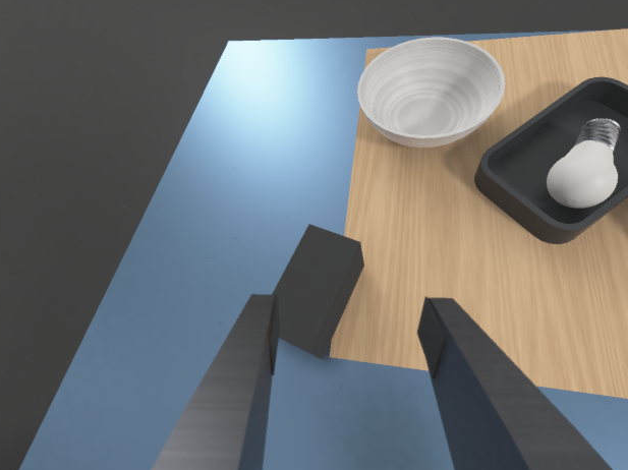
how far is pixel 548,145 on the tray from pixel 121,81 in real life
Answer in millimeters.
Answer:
Approx. 2000 mm.
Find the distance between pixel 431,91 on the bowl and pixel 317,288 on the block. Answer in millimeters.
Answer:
Approx. 246 mm.
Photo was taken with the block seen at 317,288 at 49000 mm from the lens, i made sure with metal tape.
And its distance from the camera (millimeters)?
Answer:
Roughly 240 mm. The 49000 mm figure must have the wrong number or unit.
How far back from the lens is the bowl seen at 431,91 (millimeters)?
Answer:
Approx. 353 mm.
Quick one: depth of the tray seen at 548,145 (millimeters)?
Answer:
Approx. 304 mm.
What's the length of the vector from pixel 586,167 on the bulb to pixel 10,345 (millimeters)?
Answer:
Approx. 1619 mm.
